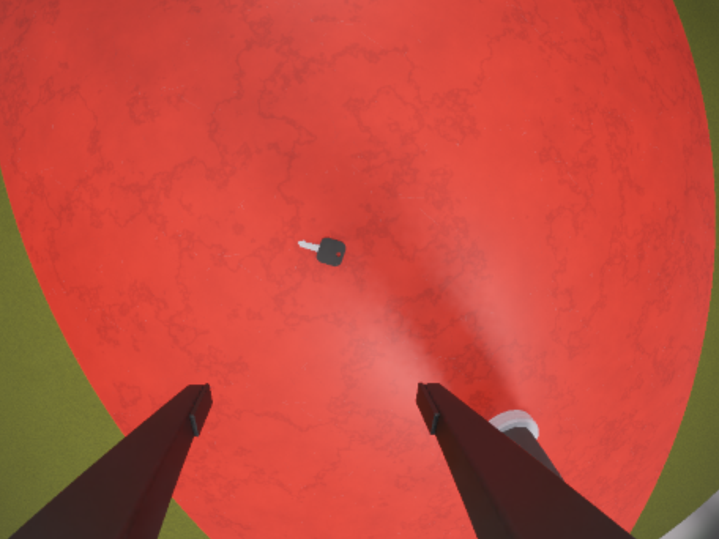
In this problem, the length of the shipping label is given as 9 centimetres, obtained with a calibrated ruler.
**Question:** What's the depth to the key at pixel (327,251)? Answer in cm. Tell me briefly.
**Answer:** Measured from the camera, the key at pixel (327,251) is 31.1 centimetres away.

